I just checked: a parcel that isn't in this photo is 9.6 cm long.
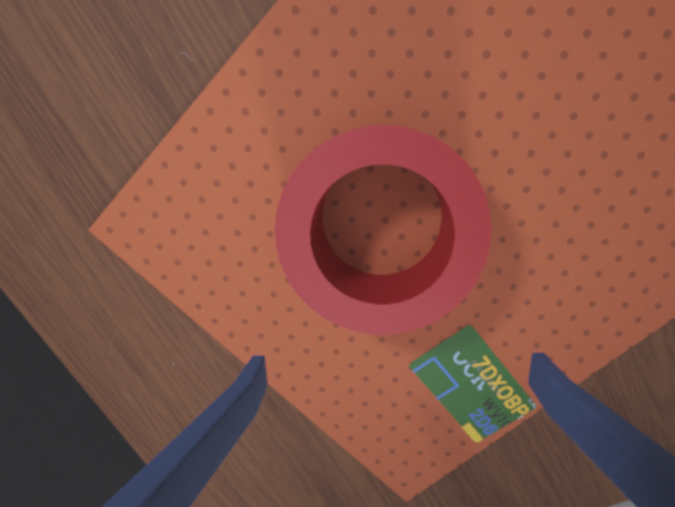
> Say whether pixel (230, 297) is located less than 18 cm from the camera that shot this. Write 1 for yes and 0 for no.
0
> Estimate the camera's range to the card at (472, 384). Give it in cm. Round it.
28
